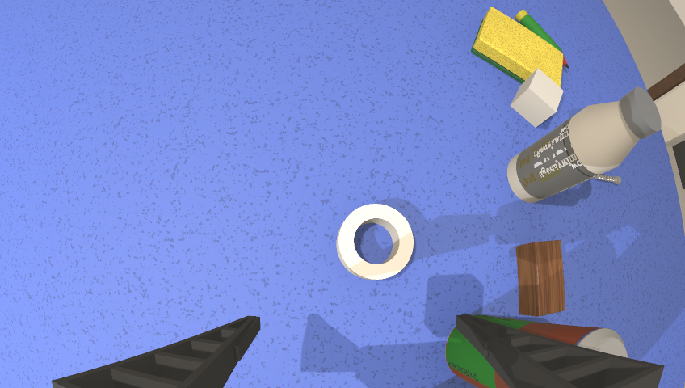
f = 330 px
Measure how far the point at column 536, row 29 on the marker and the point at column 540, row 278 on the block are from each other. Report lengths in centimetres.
around 28.9 cm
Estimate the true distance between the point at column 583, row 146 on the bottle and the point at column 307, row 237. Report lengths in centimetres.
around 20.4 cm
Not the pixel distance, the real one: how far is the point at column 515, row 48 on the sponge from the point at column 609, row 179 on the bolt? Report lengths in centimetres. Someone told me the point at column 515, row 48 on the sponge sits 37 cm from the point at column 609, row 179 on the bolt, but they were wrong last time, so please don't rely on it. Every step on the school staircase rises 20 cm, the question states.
around 17.5 cm
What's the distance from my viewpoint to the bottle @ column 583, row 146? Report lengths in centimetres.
around 17.3 cm
